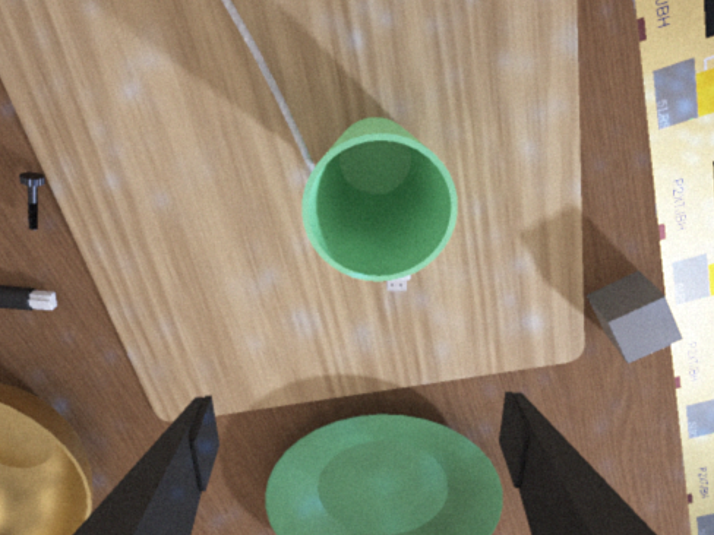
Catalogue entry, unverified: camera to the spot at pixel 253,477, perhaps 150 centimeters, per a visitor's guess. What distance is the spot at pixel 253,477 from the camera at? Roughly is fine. 48 centimeters.
